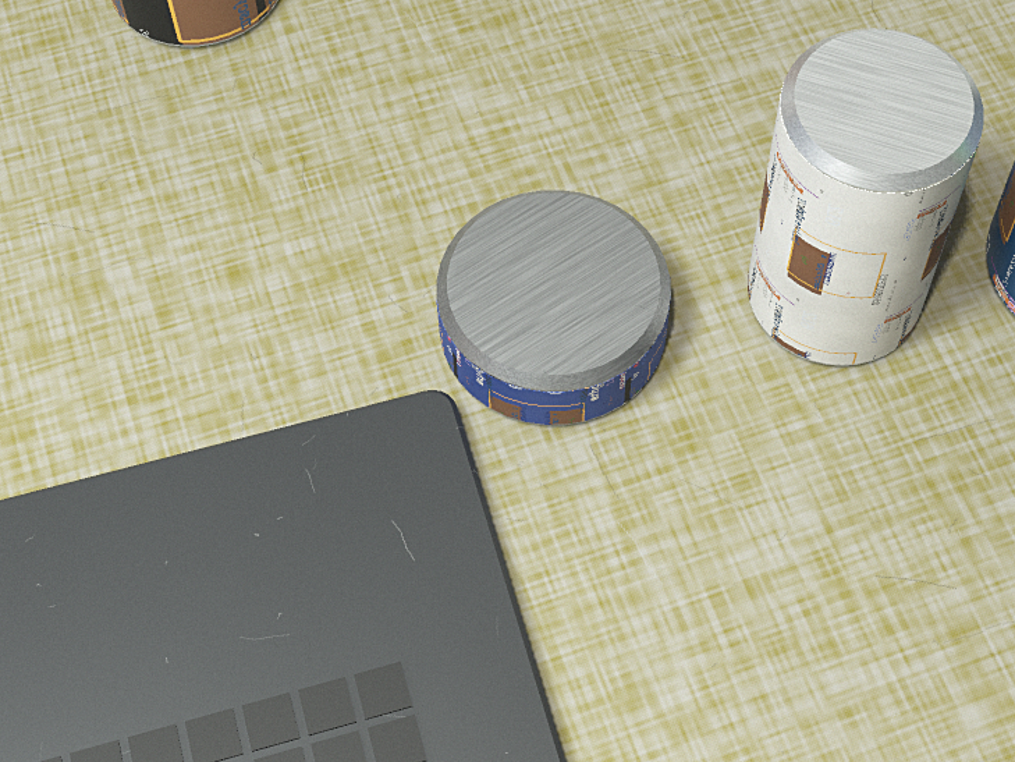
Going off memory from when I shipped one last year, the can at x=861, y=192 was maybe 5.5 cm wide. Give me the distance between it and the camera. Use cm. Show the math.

True size ≈ 6.3 cm
Edge pixels: (767, 166), (948, 226)
Size in the image = √((948 - 767)² + (226 - 166)²) = 191 px
Focal length ≈ 1860 px
Depth = focal length · true size / size in the image = 1860 · 6.3 / 191 = 61.4 cm
